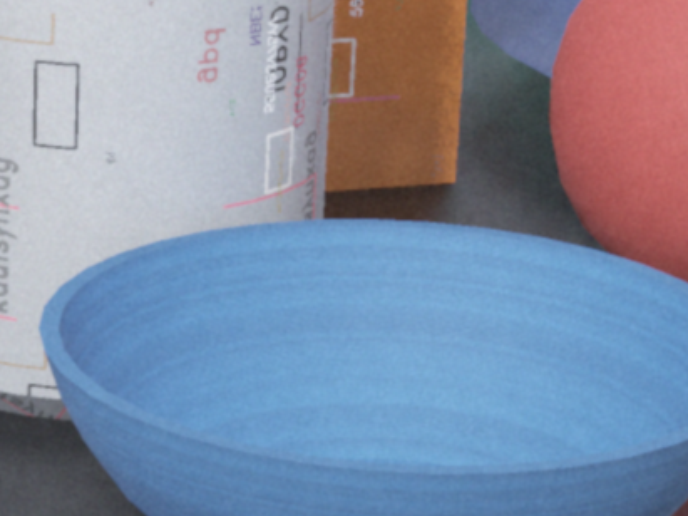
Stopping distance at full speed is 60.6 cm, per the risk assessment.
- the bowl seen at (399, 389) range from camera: 60 cm
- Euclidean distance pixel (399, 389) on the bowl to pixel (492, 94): 21.7 cm
